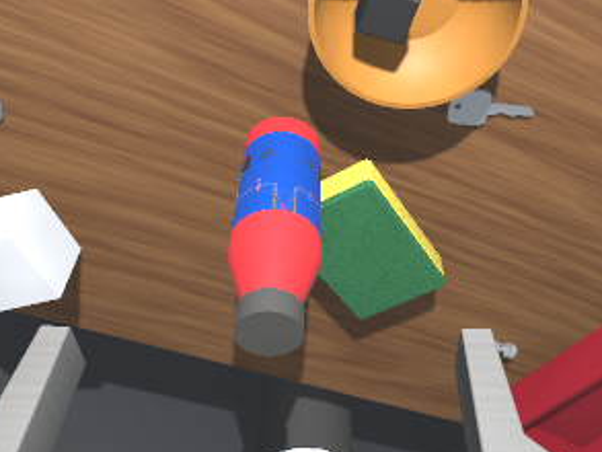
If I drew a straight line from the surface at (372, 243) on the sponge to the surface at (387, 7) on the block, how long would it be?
156 millimeters

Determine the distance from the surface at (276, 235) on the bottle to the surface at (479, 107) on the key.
146 millimeters

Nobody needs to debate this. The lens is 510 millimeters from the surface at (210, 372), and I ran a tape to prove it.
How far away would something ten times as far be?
5100 millimeters

